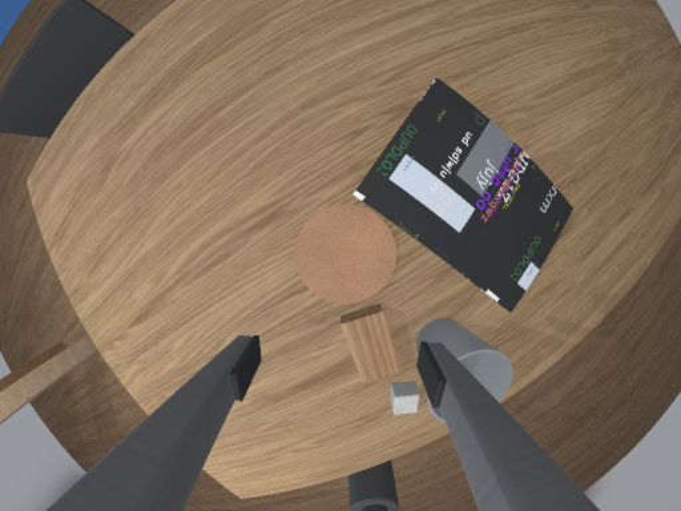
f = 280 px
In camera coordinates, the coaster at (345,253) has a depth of 283 millimetres.
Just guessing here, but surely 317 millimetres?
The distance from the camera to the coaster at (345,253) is 283 millimetres.
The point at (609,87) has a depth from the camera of 233 millimetres.
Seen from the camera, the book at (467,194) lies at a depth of 259 millimetres.
